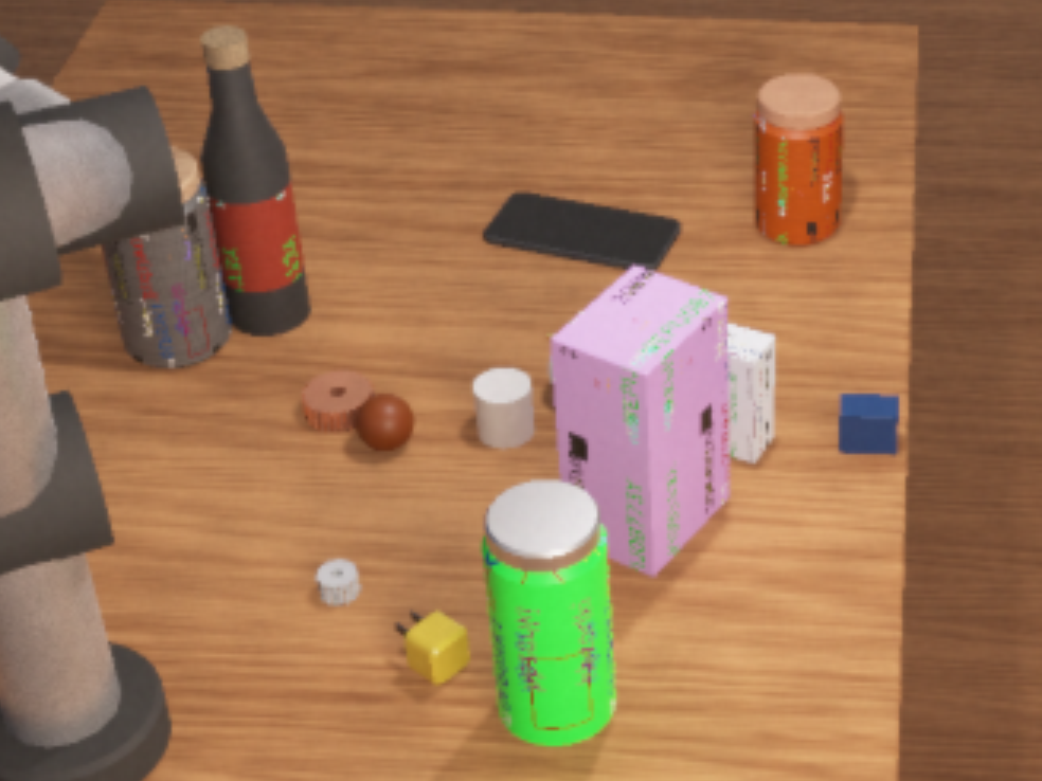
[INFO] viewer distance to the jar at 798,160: 1.62 meters
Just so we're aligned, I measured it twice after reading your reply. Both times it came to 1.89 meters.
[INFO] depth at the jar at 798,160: 1.89 meters
